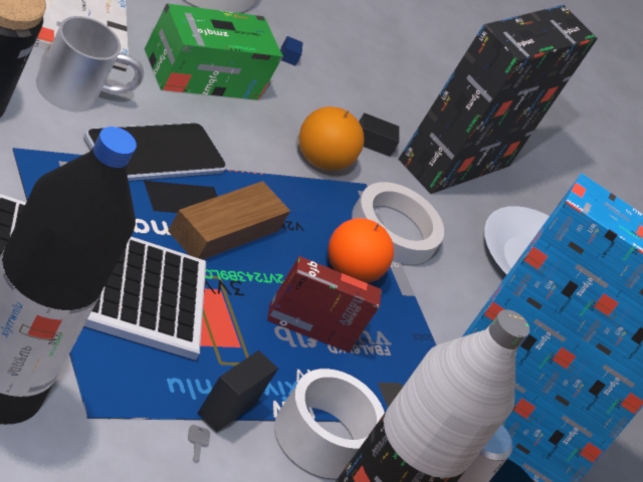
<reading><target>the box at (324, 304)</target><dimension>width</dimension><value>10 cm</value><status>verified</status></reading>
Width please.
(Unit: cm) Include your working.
Real size = 10.0 cm (as stated)
No estimate is needed, so the answer is 10.0 cm.
